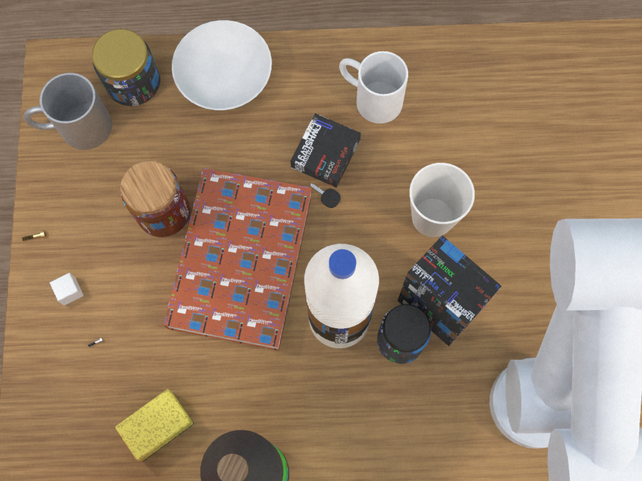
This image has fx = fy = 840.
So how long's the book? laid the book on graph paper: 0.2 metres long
0.2 metres end to end.
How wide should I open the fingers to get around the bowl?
0.13 metres wide.
